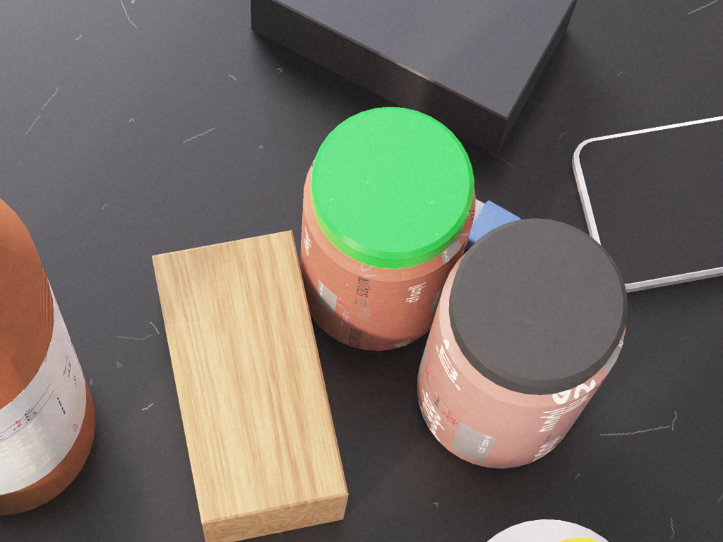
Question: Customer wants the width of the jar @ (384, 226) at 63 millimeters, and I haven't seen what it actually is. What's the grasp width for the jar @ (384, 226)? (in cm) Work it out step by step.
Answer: Distance from the camera ≈ 66.6 cm
Edge pixels: (302, 224), (469, 233)
Span in the image = √((469 - 302)² + (233 - 224)²) = 167 px
Focal length ≈ 1780 px
Physical span = distance from the camera · span in the image / focal length = 66.6 · 167 / 1780 = 6.2 cm
